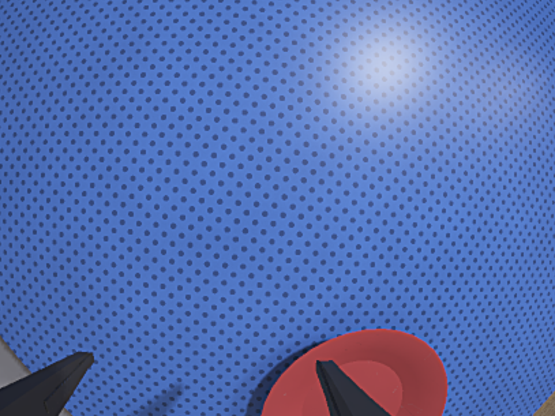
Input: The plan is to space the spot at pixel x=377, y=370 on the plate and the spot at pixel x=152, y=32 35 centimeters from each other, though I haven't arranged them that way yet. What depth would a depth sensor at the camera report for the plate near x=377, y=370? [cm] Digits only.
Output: 25
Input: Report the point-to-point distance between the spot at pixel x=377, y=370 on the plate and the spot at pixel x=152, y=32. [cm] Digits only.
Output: 30.2
